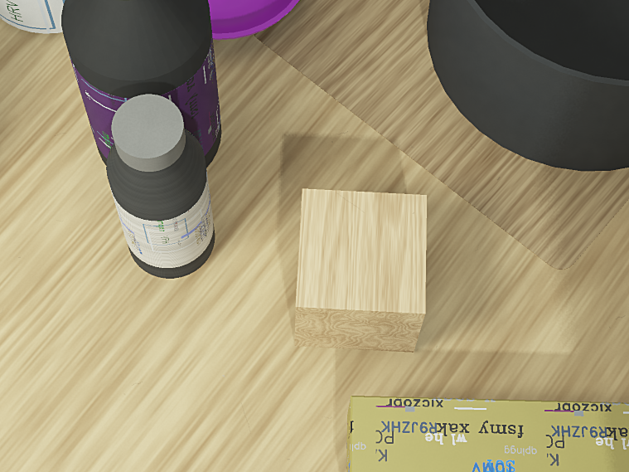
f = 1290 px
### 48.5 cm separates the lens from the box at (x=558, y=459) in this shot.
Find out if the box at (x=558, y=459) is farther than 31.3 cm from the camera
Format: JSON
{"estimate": true}

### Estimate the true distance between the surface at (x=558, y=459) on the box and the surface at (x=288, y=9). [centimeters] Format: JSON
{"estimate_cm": 22.7}

